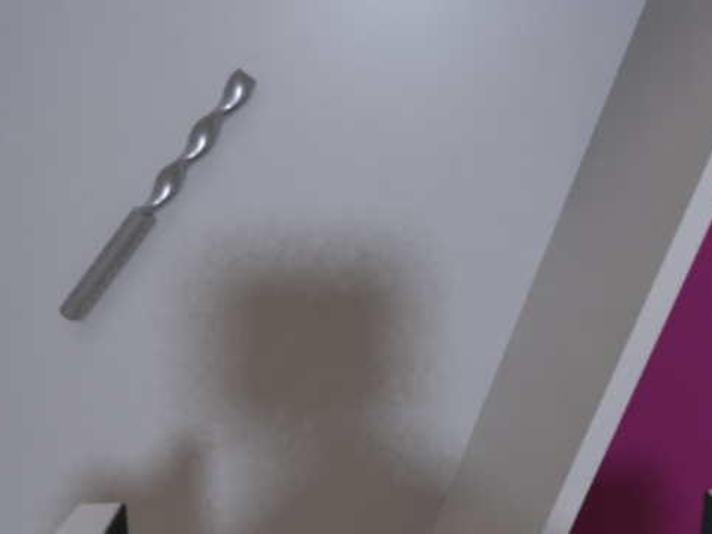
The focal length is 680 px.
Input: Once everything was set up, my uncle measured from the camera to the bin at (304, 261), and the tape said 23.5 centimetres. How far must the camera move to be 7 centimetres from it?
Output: 16.5 centimetres
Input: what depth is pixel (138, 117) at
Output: roughly 22.4 centimetres
